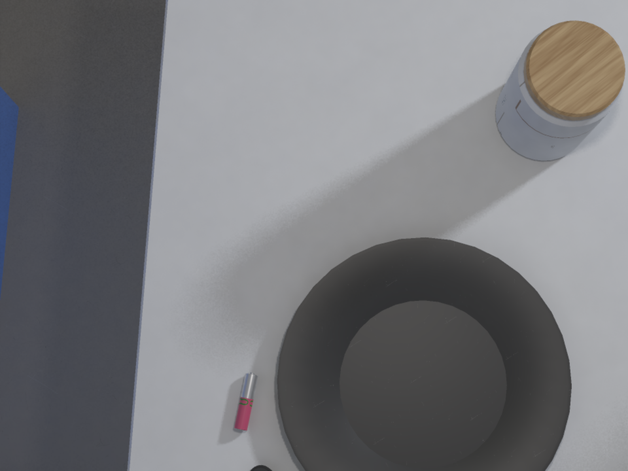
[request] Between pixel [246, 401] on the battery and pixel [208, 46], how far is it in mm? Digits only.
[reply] 290
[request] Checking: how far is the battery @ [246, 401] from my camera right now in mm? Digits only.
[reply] 1098
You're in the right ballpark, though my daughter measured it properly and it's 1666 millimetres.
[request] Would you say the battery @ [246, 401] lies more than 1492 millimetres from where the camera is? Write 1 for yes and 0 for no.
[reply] 1
